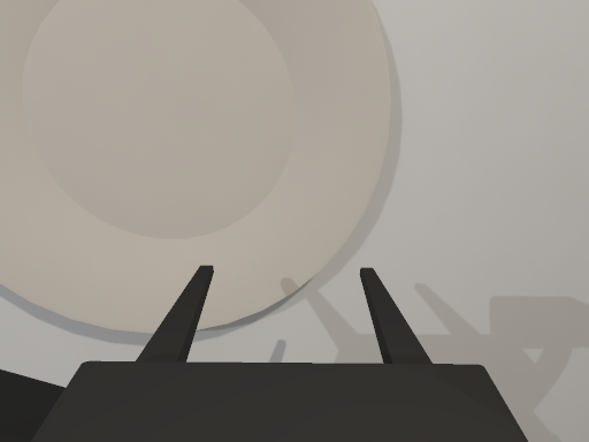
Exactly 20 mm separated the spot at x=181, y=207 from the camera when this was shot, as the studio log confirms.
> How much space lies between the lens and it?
That 20 mm doesn't fit this picture. I'd estimate 19.8 cm.
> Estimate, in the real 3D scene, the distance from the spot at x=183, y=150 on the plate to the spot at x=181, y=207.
3.5 cm
